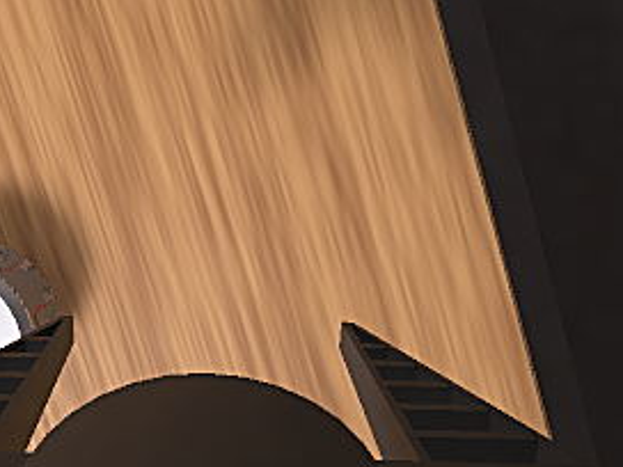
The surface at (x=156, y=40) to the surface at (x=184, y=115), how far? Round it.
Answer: 4 centimeters
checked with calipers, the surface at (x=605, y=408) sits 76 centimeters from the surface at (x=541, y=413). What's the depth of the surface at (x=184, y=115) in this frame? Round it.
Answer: 23 centimeters
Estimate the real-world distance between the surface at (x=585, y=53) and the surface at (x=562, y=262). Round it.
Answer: 36 centimeters
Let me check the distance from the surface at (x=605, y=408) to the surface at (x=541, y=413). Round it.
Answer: 76 centimeters
